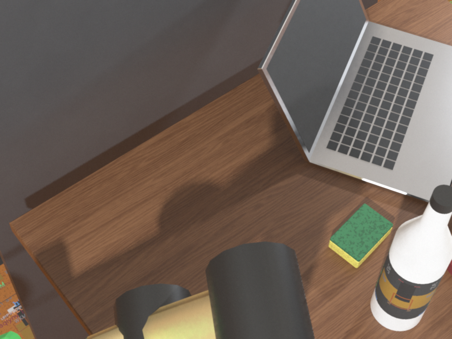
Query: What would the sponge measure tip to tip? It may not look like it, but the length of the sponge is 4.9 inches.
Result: 4.9 inches
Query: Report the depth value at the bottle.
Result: approximately 57.9 inches
